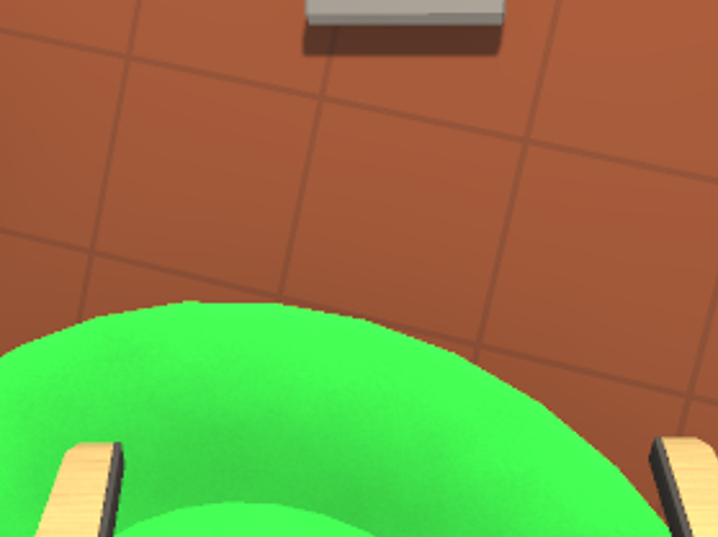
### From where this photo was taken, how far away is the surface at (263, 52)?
23.1 cm

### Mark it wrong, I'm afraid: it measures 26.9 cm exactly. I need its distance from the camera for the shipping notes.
26.9 cm

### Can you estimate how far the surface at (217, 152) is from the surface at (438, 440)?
8.7 cm

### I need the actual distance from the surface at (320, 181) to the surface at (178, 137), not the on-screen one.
3.7 cm

